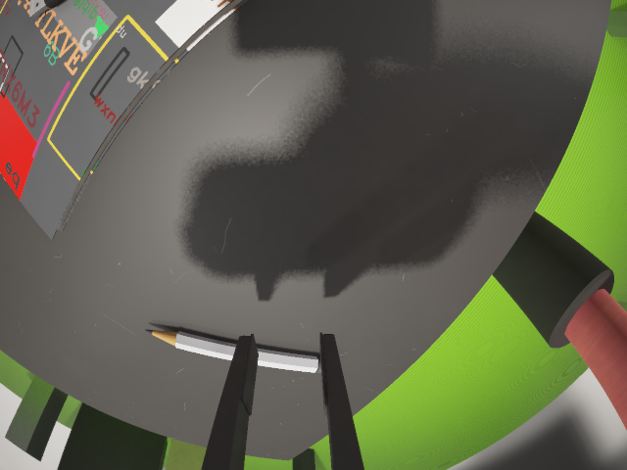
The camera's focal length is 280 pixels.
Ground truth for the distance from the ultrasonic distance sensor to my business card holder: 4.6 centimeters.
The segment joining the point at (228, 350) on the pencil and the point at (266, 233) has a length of 7.6 centimeters.
